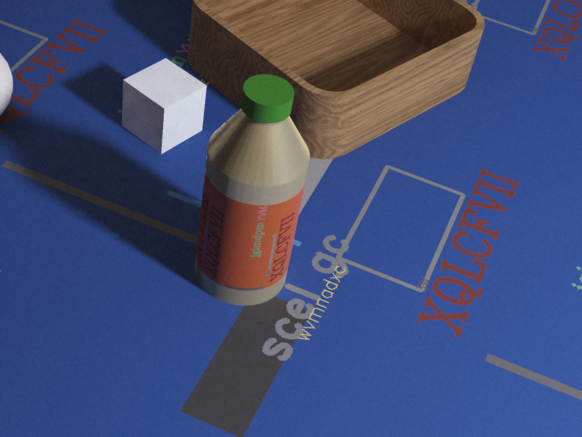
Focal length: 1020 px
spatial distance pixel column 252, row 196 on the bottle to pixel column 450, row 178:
244 mm
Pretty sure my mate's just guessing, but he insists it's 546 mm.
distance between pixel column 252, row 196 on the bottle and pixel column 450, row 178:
244 mm
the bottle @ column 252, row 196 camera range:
614 mm
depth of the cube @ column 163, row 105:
751 mm
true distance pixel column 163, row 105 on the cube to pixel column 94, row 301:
164 mm
